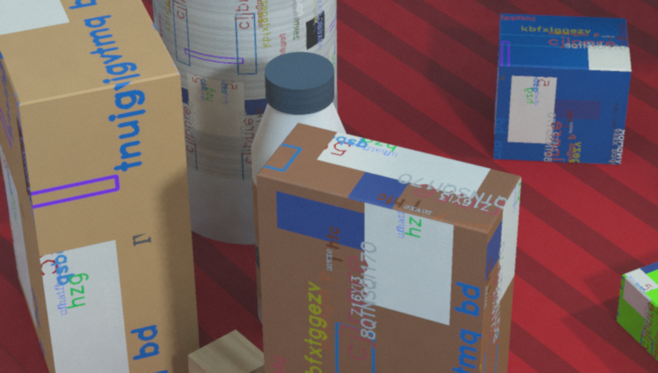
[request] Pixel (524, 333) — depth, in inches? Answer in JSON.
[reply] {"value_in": 31.7}
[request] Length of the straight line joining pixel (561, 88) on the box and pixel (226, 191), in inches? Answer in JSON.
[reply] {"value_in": 7.2}
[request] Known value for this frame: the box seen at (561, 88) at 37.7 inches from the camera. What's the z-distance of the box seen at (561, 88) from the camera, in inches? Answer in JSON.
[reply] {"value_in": 37.7}
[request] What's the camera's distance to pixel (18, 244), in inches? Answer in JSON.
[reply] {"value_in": 34.1}
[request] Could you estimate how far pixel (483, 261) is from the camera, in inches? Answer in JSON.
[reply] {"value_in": 26.1}
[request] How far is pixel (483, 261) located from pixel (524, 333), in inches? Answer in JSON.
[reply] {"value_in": 8.5}
